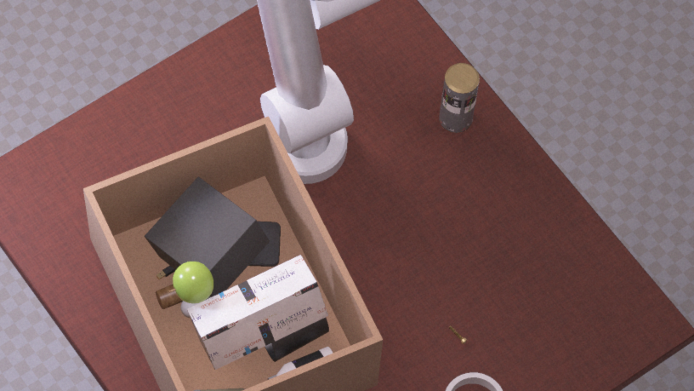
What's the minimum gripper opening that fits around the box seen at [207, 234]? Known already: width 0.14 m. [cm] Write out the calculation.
Actual size = 14.0 cm (from the question)
Answer: 14.0 cm
